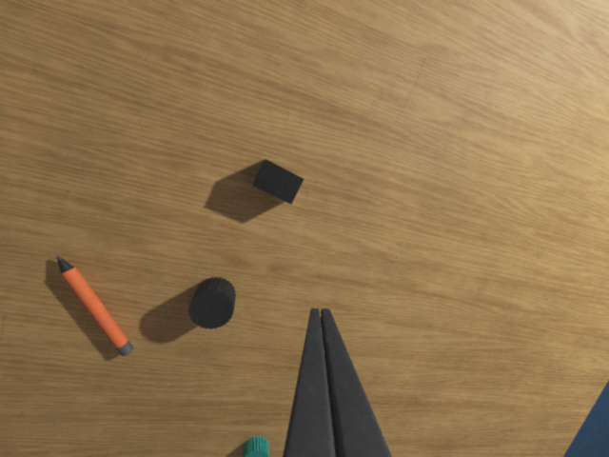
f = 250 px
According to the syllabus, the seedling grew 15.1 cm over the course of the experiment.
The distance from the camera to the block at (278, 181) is 20.5 cm.
